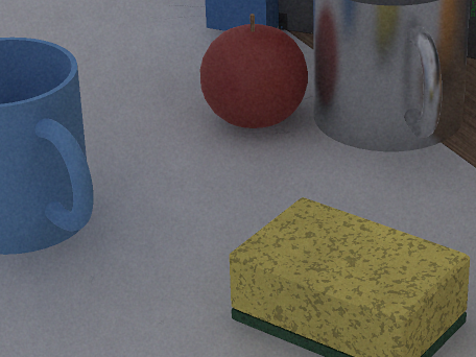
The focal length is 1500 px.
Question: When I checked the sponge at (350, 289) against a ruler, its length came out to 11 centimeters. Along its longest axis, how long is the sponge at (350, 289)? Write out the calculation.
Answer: Real size = 11.0 cm (from the question)
So the length is 11.0 cm.
